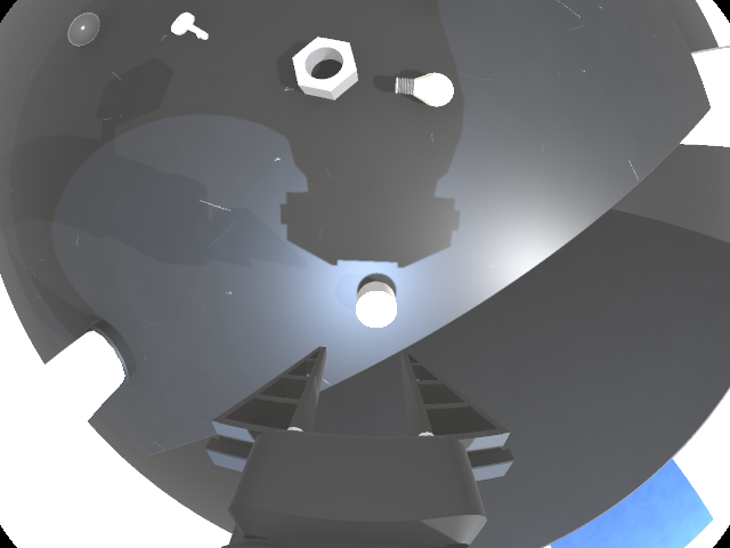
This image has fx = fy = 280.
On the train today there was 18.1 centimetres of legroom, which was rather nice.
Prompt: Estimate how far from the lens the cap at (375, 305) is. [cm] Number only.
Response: 19.3

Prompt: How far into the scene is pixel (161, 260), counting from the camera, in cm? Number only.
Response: 20.5

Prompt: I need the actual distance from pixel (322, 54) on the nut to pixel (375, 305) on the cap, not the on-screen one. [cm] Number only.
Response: 18.2

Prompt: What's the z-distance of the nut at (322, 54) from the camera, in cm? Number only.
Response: 14.5

